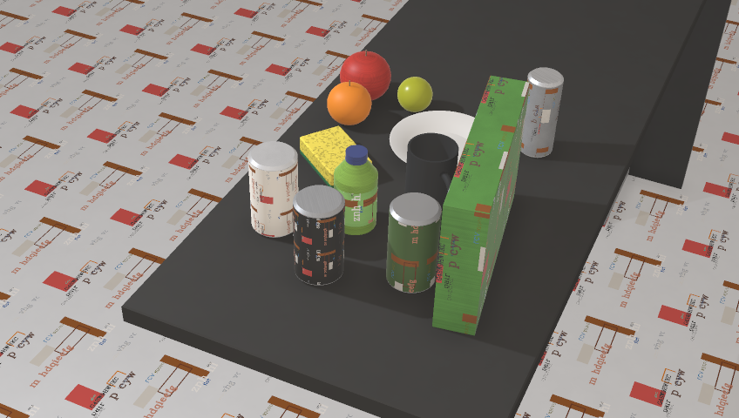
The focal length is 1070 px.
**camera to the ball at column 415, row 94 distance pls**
1.7 m

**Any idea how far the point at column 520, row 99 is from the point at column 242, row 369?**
1.29 m

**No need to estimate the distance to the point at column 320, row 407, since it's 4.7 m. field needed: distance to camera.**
4.7 m

